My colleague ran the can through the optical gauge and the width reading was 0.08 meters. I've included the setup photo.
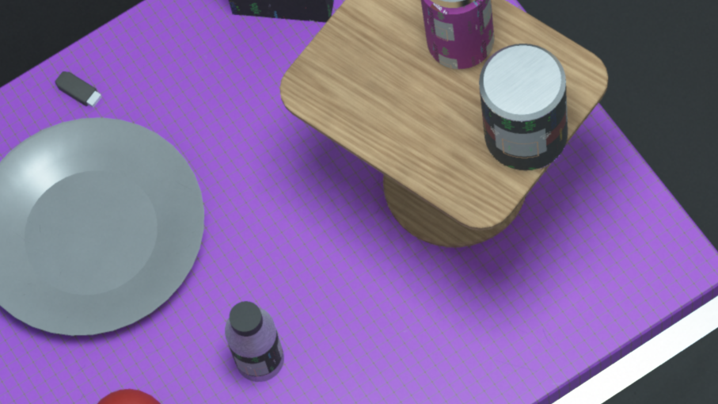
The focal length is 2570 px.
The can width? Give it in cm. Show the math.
Real span ~ 8.0 cm (as stated)
No estimate is needed, so the answer is 8.0 cm.
